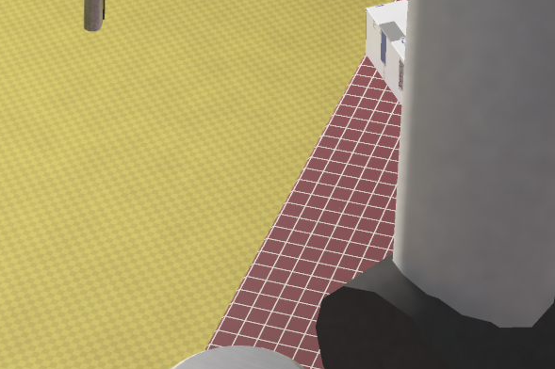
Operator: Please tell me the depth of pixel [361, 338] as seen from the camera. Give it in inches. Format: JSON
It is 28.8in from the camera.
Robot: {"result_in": 28.8}
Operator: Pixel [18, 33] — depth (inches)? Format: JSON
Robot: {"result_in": 102.8}
